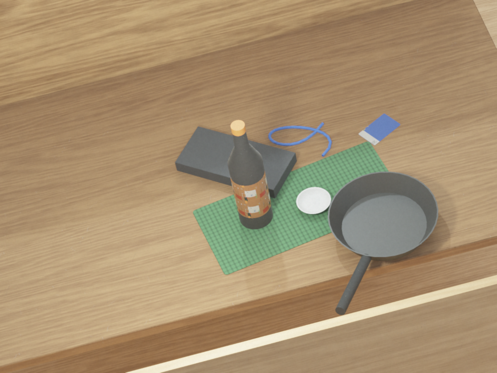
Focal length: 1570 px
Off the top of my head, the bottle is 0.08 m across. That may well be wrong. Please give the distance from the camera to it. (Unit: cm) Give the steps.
Actual size: about 7.6 cm
Edge pixels: (230, 178), (264, 171)
Size in the image = sqrt((264 - 230)^2 + (178 - 171)^2) = 35 px
Depth = focal length * actual size / size in the image = 1570 * 7.6 / 35 = 340.9 cm
